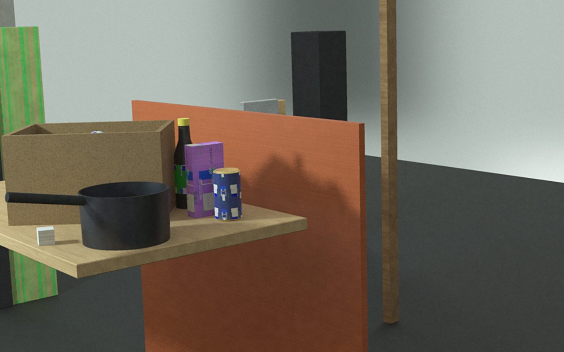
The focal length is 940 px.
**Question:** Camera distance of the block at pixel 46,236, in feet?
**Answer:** 6.8 feet

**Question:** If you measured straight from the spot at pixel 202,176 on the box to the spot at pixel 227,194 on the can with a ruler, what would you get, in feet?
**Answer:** 0.3 feet

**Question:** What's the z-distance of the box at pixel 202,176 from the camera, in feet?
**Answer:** 7.5 feet

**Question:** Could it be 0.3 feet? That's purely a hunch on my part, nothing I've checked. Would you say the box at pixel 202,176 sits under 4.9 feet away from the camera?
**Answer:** no

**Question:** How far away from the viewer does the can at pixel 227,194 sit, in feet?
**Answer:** 7.3 feet

